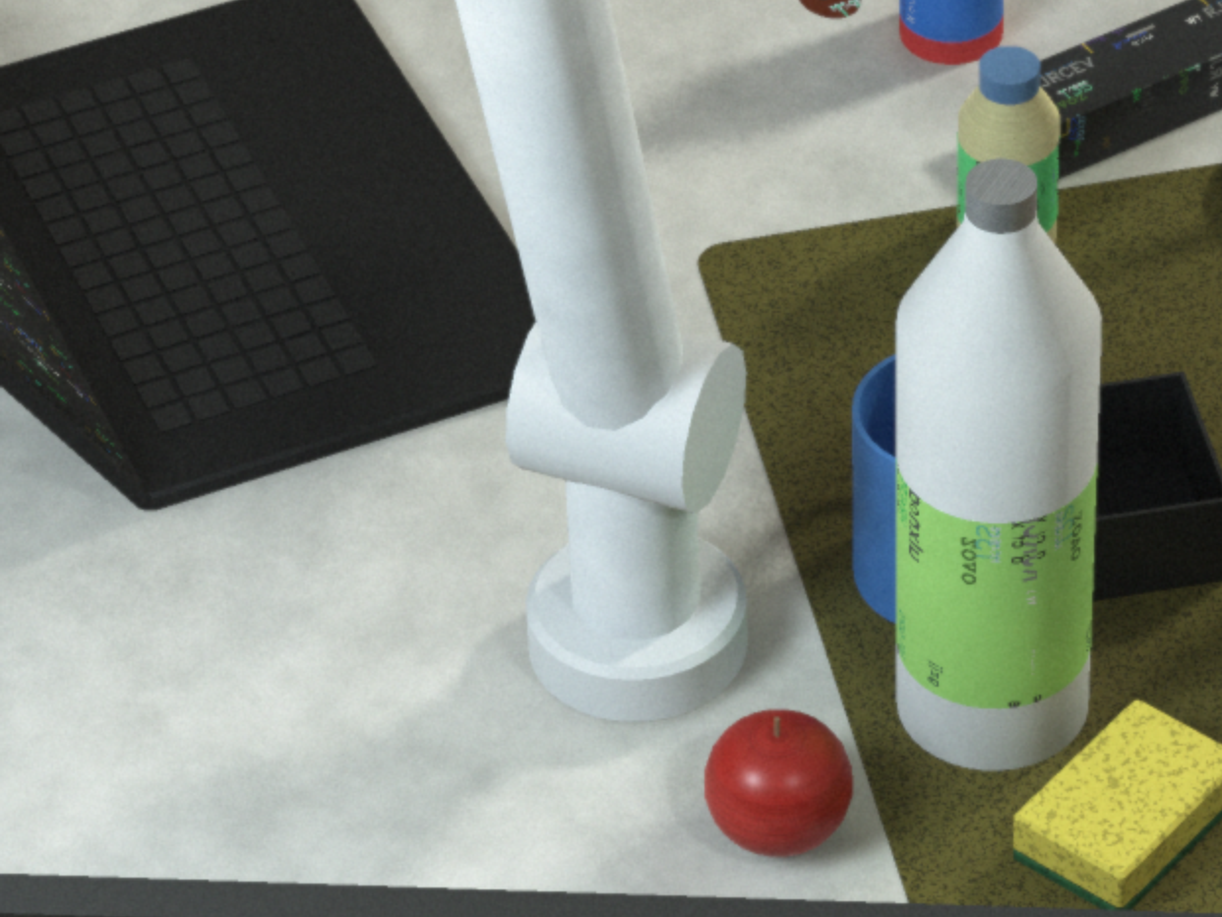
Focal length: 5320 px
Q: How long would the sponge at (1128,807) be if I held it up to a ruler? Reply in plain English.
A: 0.1 m or so.
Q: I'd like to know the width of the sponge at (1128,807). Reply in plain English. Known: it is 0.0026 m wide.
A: Roughly 0.07 m. The 0.0026 m figure must have the wrong number or unit.
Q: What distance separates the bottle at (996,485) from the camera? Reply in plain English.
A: I'd estimate 2.29 m.
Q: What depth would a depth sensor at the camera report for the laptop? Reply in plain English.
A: I'd say 2.65 m.
